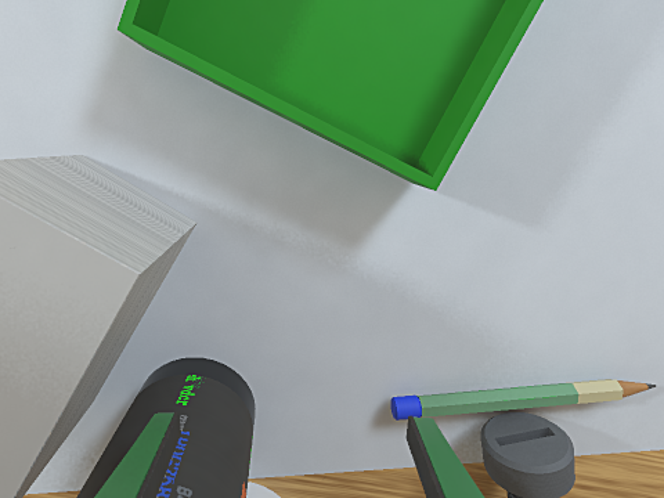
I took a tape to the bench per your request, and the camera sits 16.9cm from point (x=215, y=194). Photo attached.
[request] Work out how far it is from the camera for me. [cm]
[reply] 16.9 centimetres
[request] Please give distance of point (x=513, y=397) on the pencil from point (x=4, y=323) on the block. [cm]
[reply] roughly 21 centimetres
